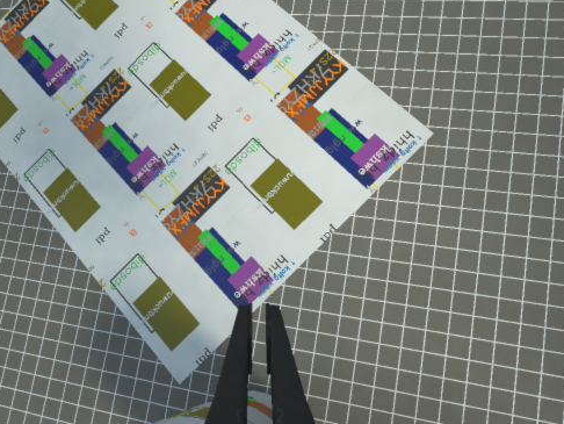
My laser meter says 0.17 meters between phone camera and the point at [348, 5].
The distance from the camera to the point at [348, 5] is 0.17 meters.
